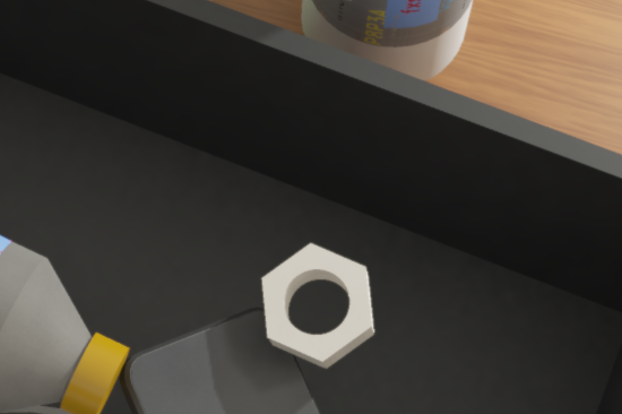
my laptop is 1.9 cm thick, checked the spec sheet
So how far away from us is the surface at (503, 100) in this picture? It's roughly 79.9 cm from the lens.
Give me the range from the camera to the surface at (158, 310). 74.9 cm, roughly.
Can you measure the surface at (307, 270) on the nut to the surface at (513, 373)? Approximately 13.7 cm.
